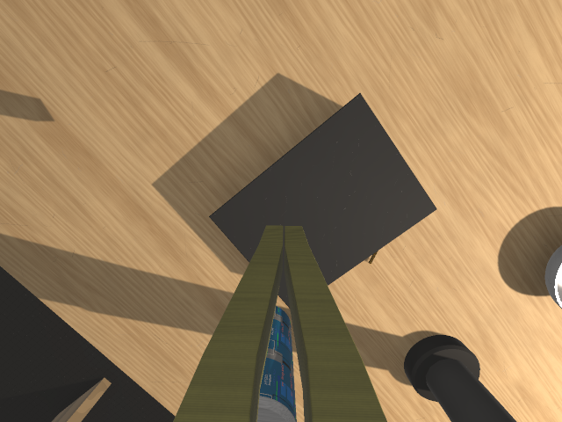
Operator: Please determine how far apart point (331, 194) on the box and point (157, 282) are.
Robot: ~244mm.
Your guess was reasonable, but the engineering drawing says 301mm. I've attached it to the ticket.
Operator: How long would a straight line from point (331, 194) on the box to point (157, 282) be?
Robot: 301mm.
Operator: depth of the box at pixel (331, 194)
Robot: ~250mm.
